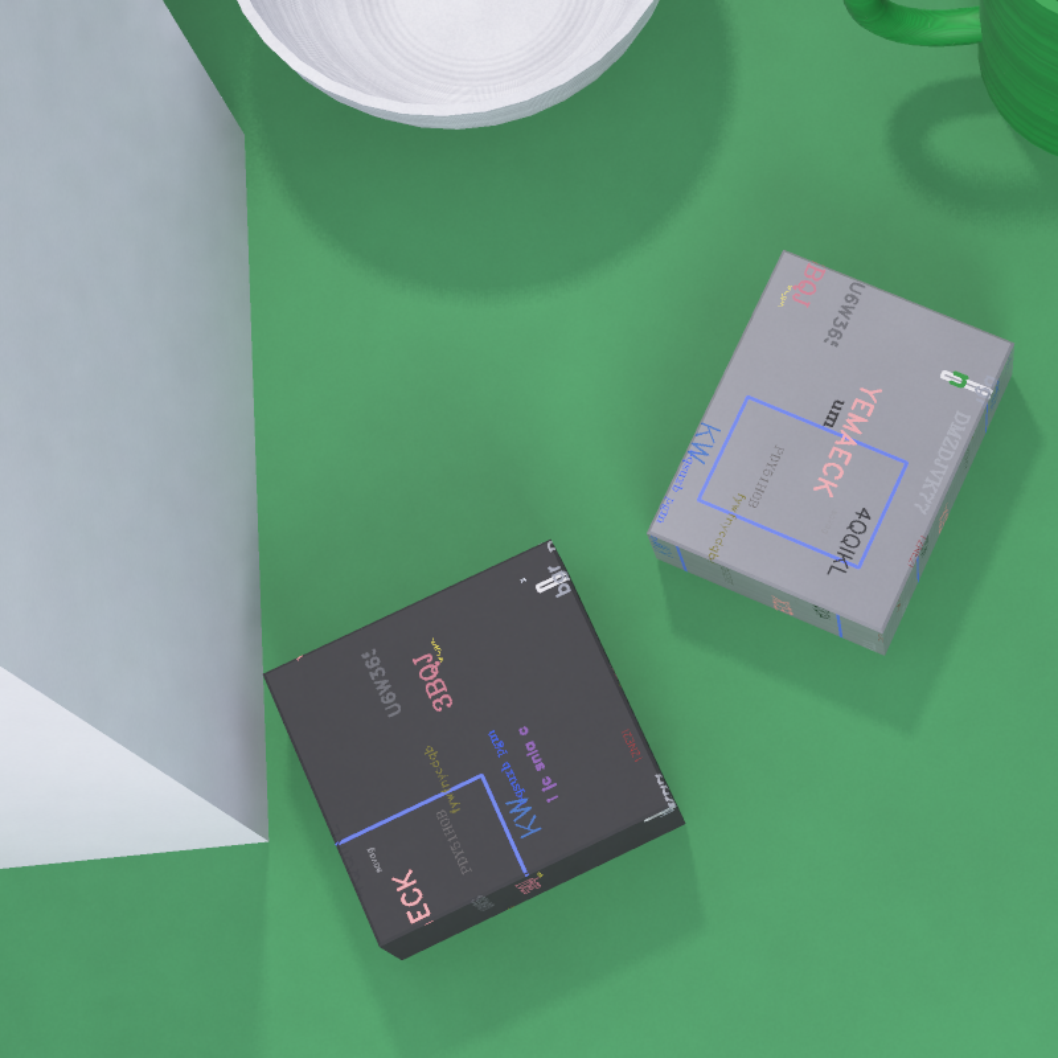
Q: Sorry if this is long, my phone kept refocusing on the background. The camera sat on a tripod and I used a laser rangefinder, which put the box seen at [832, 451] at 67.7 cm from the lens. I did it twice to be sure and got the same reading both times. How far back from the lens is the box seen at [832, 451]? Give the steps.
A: Depth ≈ 67.7 cm (your figure)
No estimate is needed, so the answer is 67.7 cm.
